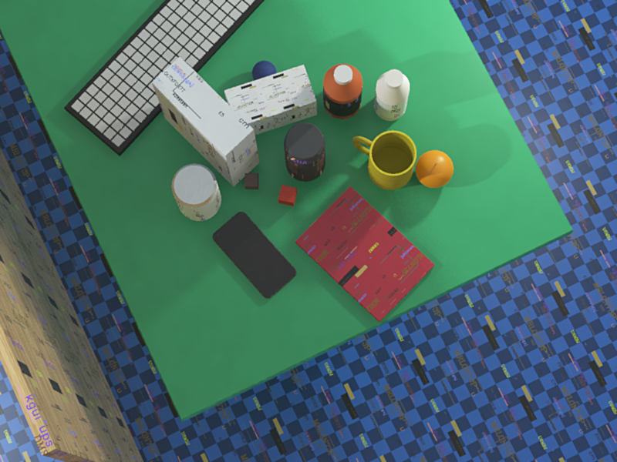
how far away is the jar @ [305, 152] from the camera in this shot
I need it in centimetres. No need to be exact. 226 centimeters
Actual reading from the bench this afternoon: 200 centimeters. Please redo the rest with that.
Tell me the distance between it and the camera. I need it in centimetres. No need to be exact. 200 centimeters
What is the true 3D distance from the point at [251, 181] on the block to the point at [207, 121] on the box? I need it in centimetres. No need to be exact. 17 centimeters
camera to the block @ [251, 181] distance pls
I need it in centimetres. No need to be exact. 210 centimeters
